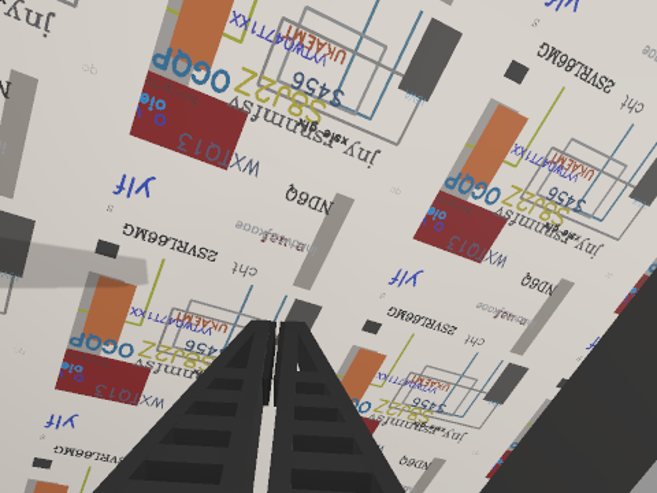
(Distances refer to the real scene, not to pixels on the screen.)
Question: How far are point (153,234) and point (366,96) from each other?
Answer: 6.8cm

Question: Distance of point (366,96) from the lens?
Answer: 12.4cm

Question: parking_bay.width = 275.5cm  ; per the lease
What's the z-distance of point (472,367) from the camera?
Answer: 17.4cm

